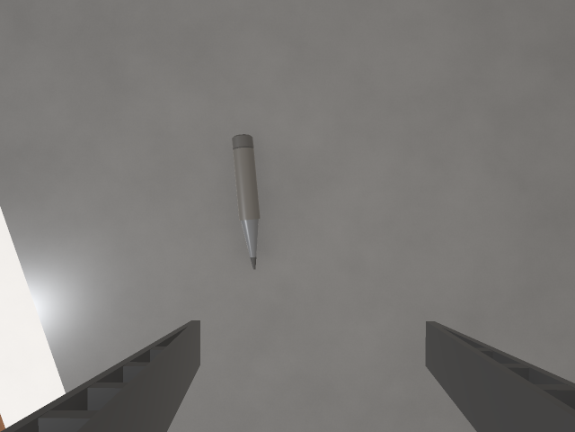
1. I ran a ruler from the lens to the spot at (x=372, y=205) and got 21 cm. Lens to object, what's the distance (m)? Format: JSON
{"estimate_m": 0.21}
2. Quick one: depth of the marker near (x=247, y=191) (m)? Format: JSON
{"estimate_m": 0.198}
